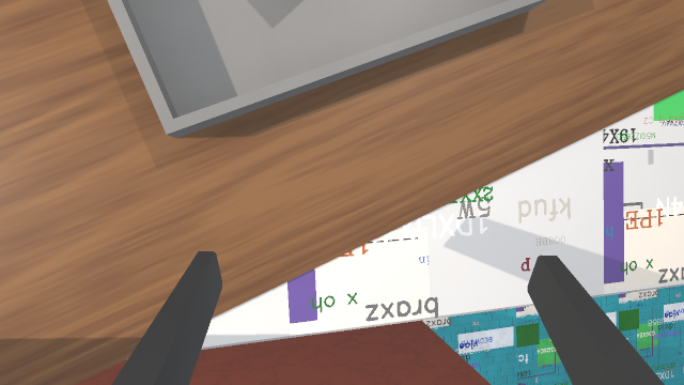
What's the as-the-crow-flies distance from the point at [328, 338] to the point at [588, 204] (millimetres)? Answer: 749 mm
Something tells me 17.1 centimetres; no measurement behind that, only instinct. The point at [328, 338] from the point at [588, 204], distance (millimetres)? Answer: 749 mm
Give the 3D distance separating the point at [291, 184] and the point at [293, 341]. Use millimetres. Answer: 767 mm
